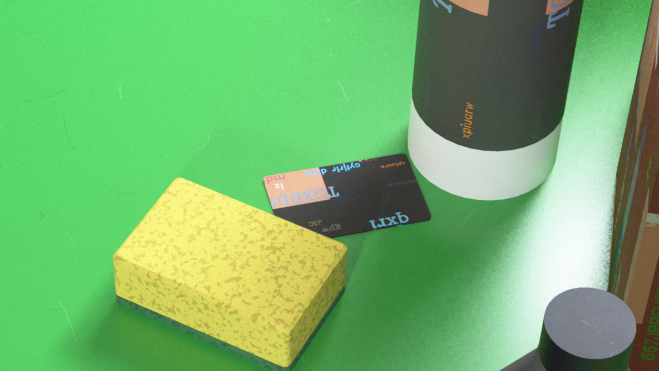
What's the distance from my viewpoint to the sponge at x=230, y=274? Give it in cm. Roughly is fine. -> 97 centimeters
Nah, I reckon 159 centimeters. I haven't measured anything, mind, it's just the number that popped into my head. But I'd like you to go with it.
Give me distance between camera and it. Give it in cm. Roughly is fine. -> 97 centimeters
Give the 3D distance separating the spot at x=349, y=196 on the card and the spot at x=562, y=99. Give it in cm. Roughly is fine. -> 13 centimeters
